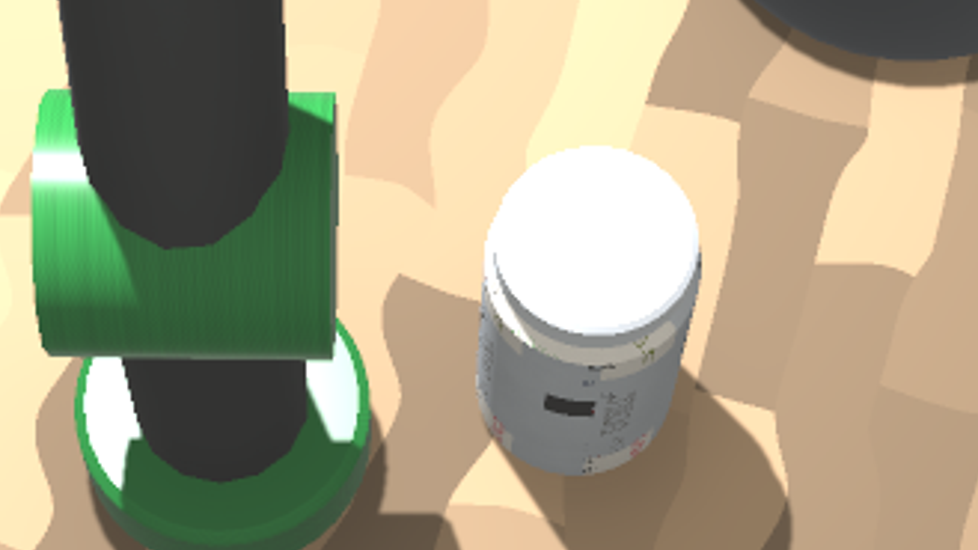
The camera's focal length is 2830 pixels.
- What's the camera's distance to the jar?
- 86.4cm
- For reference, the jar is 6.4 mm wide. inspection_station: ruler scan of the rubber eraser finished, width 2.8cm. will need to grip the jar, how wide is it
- 6.4 mm can't be right. It looks like about 6.4cm.
